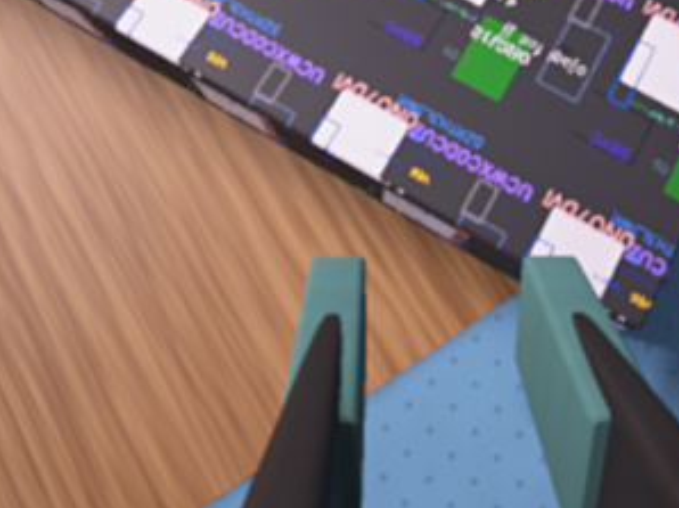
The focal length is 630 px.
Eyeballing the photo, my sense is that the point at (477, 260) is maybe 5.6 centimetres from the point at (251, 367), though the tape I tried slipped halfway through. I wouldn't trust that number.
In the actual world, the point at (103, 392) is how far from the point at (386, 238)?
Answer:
approx 8.6 centimetres
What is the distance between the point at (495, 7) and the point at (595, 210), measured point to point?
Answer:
Approximately 5.7 centimetres.
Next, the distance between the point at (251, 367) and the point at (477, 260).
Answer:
About 6.8 centimetres apart.
